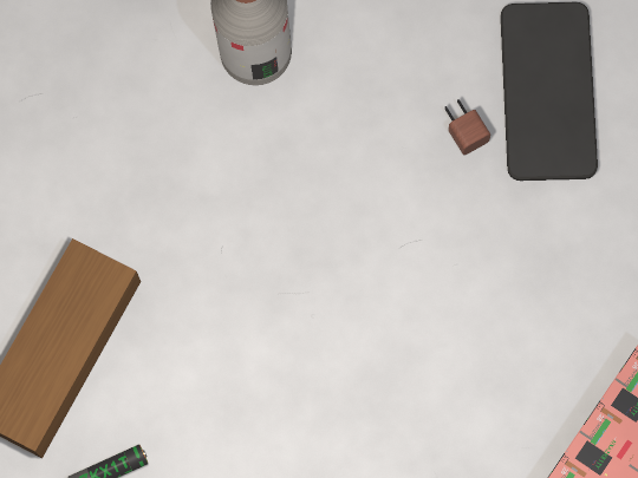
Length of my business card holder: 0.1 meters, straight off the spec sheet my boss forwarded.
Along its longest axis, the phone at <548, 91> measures 0.16 meters.
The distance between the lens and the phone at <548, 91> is 1.86 meters.
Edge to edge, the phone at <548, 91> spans 0.08 meters.
